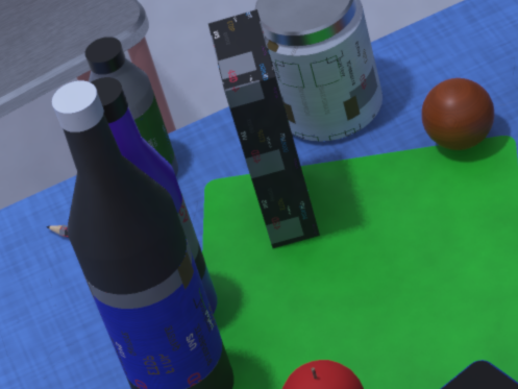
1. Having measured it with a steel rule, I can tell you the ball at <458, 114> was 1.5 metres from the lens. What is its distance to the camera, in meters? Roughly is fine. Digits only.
1.5
